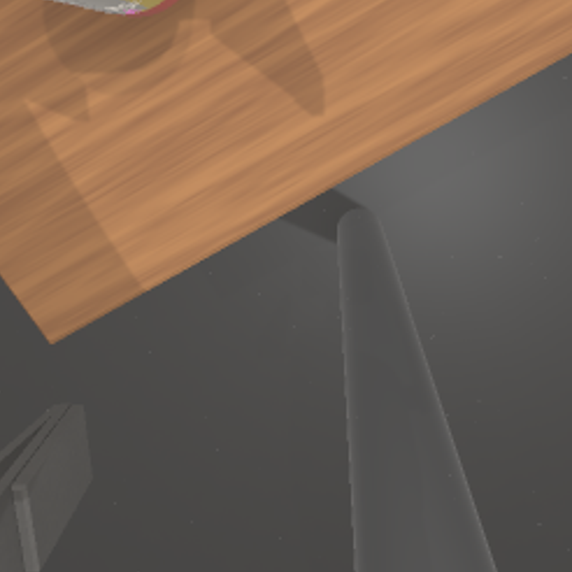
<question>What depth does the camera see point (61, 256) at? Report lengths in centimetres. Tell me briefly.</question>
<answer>Approximately 27.1 cm.</answer>
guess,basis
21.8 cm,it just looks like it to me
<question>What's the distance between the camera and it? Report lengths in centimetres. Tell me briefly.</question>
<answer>About 27.1 cm from the camera.</answer>
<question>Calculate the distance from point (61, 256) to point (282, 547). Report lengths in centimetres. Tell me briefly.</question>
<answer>Around 130.2 cm, point to point.</answer>
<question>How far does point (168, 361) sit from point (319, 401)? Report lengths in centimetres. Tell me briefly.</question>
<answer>Approximately 32.7 cm.</answer>
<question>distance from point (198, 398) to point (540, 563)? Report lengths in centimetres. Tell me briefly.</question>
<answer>Roughly 86.6 cm in a straight line.</answer>
